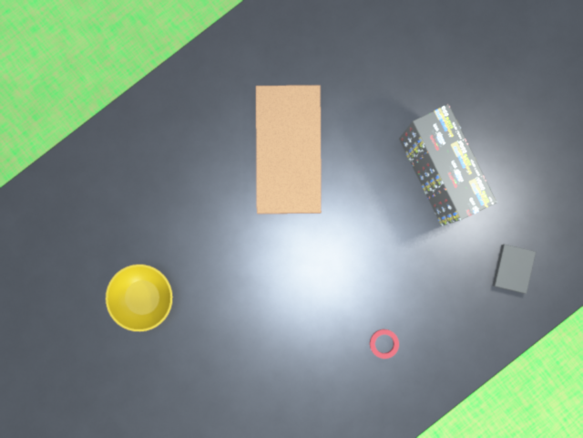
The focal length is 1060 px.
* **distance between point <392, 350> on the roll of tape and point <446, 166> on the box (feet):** 1.2
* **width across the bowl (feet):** 0.4
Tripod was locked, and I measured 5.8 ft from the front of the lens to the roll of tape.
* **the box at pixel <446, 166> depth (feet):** 5.2
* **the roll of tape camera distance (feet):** 5.8
